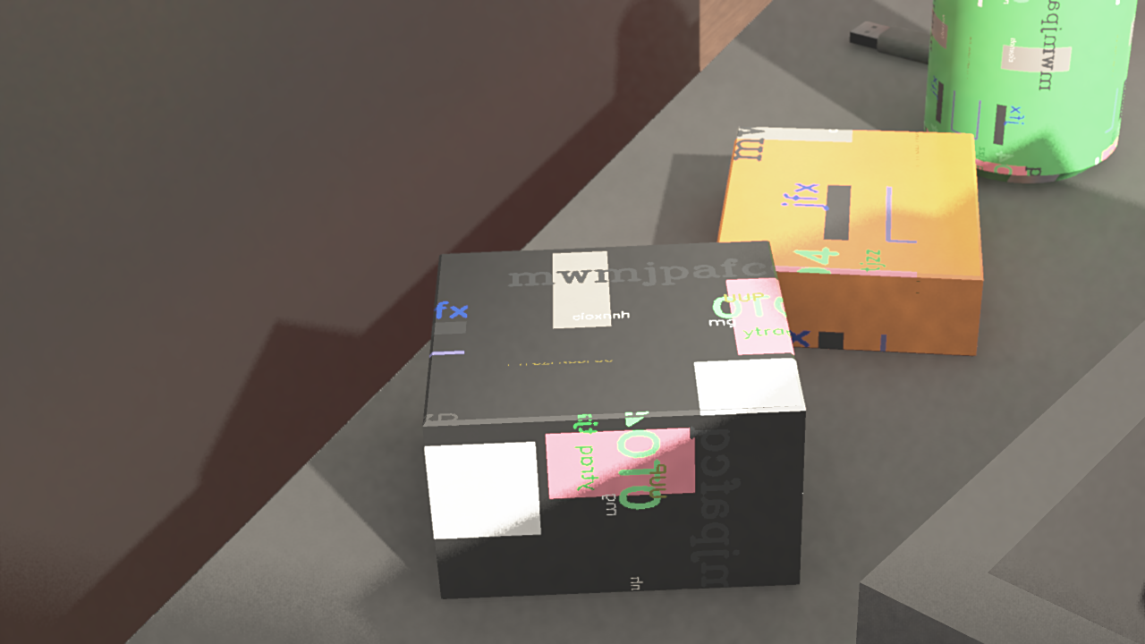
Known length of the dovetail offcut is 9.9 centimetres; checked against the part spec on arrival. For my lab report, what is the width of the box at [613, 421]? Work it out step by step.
Distance from the camera ≈ 38.9 cm
Endpoints: (422, 427), (805, 411)
Size in pixels = √((805 - 422)² + (427 - 411)²) = 383 px
Focal length ≈ 1780 px
Physical size = distance from the camera × size in pixels / focal length = 38.9 × 383 / 1780 = 8.4 cm
